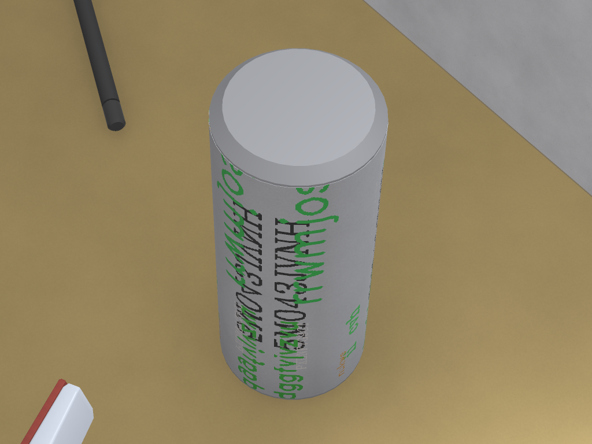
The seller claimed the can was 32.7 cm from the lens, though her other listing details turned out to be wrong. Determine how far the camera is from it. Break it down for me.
Physical size ~ 5.1 cm
Endpoints: (214, 223), (377, 223)
Apparent size = 377 - 214 = 163 px
Focal length ~ 1430 px
Depth = focal length * physical size / apparent size = 1430 * 5.1 / 163 = 44.7 cm
